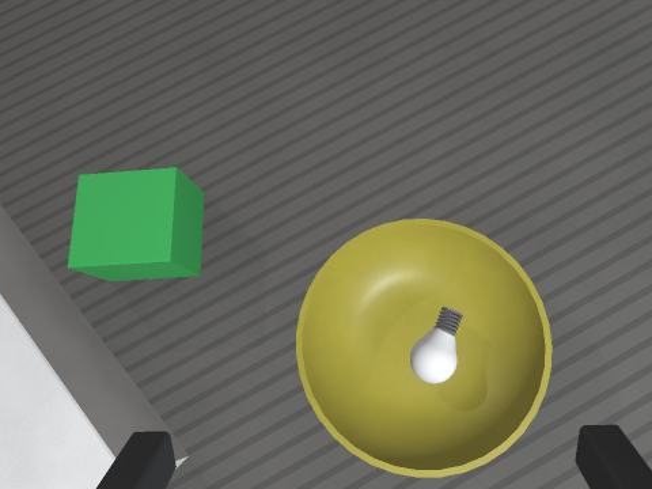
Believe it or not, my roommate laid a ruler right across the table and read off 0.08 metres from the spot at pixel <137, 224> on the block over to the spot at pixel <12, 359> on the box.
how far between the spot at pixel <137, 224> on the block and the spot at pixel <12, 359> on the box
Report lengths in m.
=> 0.08 metres
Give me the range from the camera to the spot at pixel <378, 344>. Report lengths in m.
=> Approx. 0.25 metres
